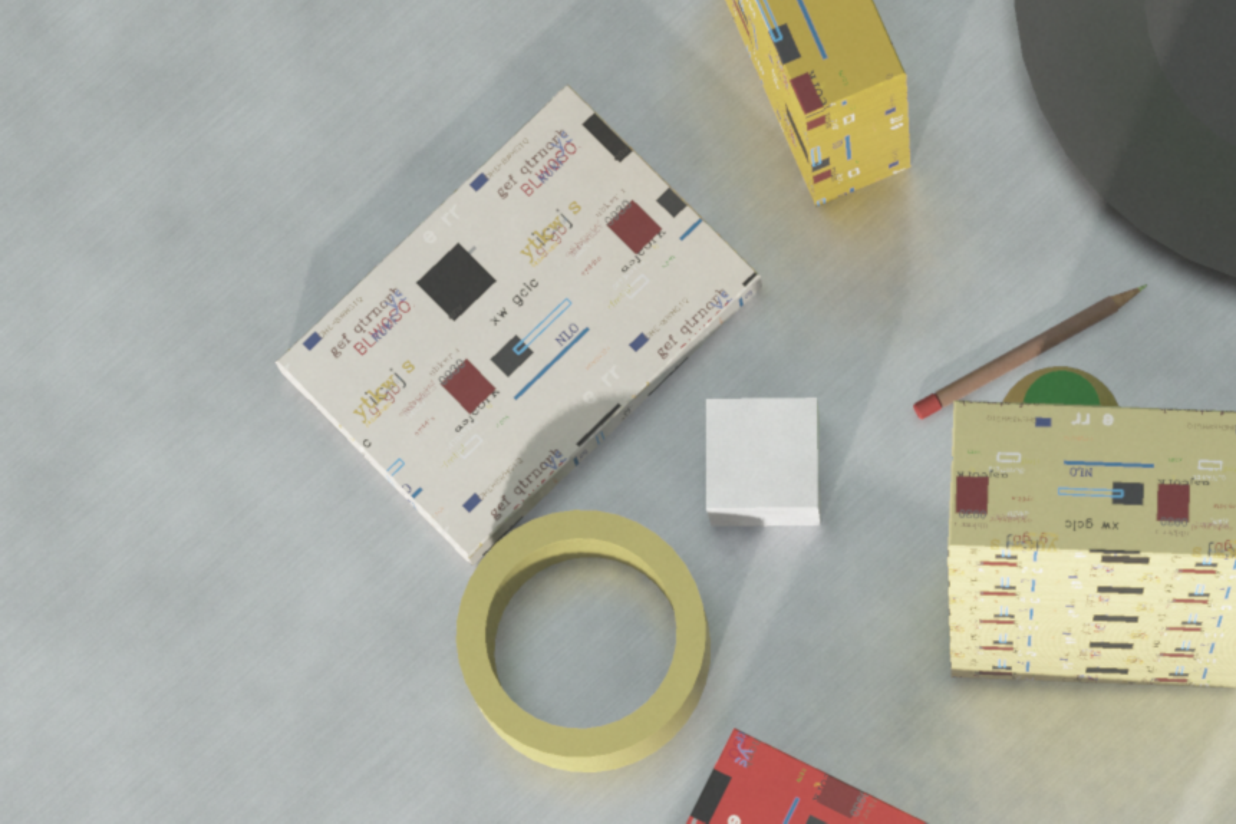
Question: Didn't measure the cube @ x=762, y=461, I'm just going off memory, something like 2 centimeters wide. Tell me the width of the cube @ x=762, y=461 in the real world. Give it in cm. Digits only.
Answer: 4

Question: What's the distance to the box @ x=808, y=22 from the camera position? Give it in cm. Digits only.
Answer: 226

